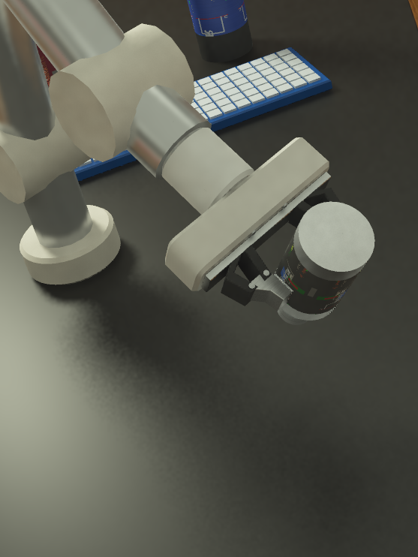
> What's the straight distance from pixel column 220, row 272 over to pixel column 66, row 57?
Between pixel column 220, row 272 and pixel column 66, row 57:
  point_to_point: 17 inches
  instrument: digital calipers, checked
17 inches
